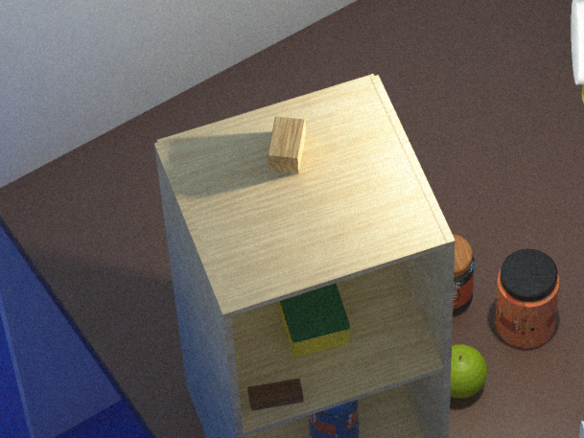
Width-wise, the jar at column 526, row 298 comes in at 0.07 m.
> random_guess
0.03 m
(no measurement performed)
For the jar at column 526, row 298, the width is 0.07 m.
